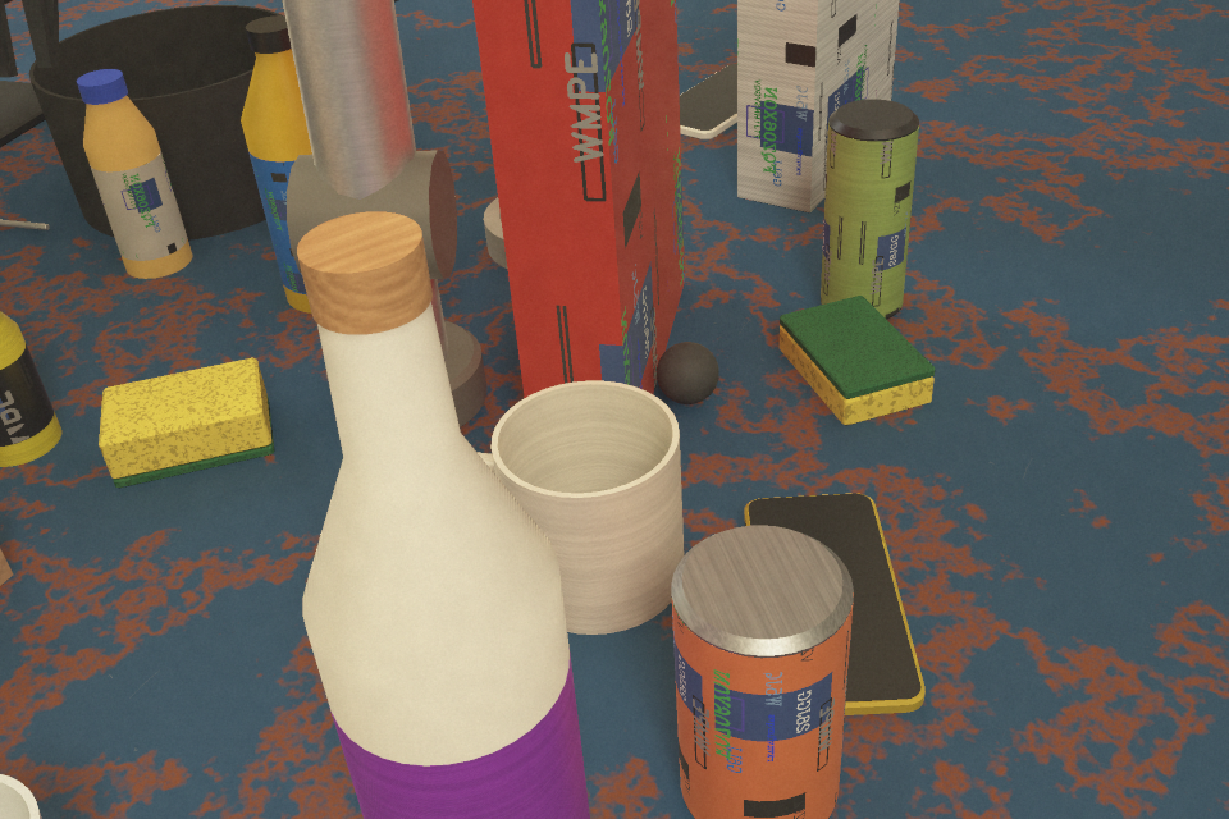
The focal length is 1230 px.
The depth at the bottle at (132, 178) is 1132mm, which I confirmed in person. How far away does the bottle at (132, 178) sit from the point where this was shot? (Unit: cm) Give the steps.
Depth ≈ 113.2 cm, as given
So the depth is 113.2 cm.
